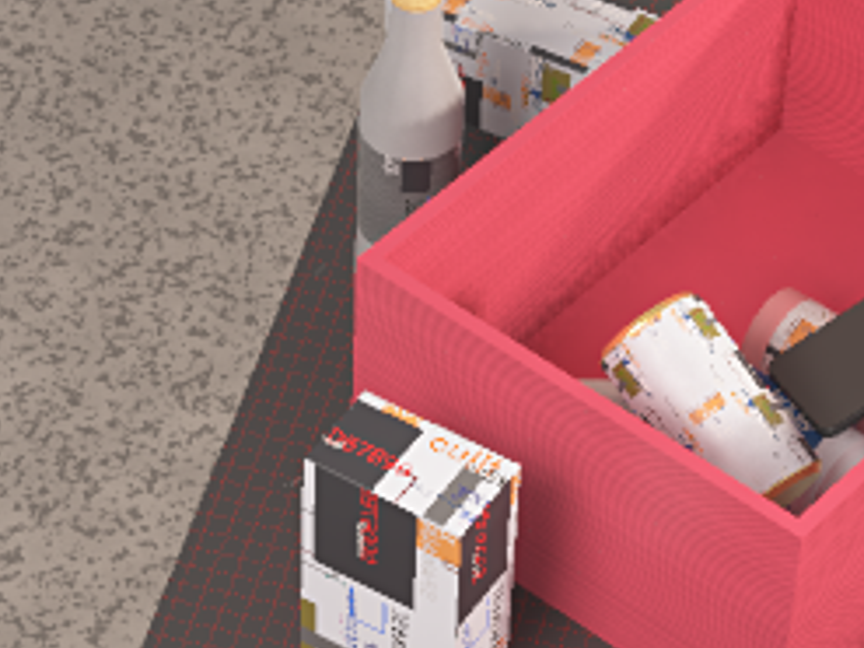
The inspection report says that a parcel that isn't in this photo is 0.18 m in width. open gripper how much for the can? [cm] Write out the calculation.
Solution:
Depth ≈ 235.1 cm
Endpoints: (673, 440), (757, 377)
Size in pixels = sqrt((757 - 673)^2 + (440 - 377)^2) = 105 px
Focal length ≈ 4380 px
Real size = depth * size in pixels / focal length = 235.1 * 105 / 4380 = 5.6 cm
